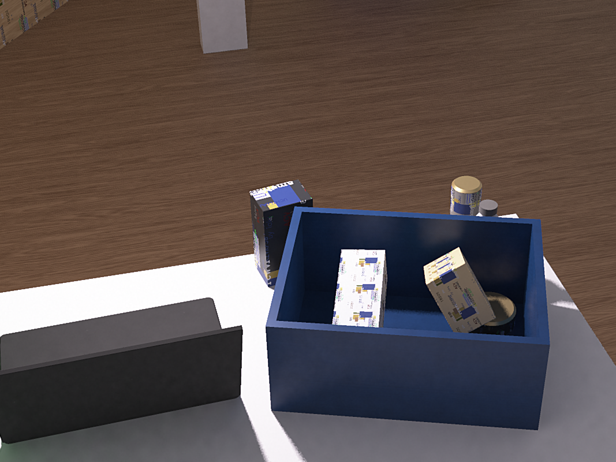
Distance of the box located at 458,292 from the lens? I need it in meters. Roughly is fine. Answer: Approximately 1.6m
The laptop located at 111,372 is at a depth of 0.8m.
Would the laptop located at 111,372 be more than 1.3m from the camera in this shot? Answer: No
